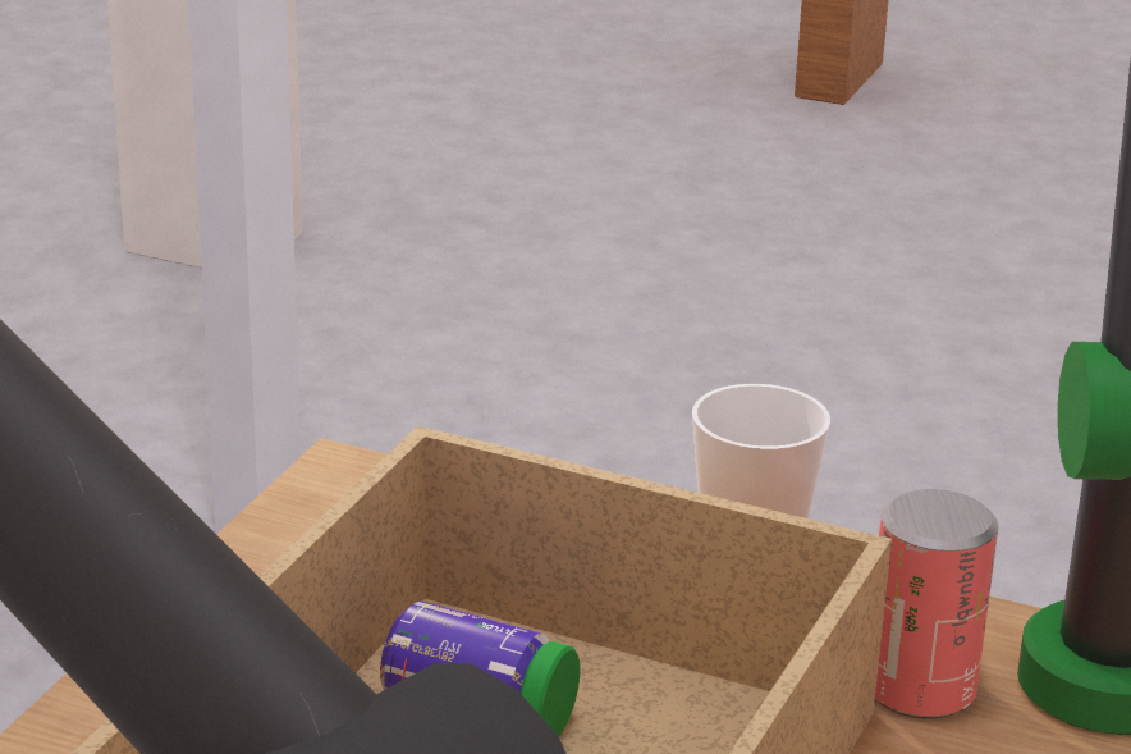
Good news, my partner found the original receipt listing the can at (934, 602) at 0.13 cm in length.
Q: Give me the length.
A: About 0.13 m, going by the photo. Is 0.13 cm a typo?
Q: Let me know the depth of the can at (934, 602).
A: 1.39 m.
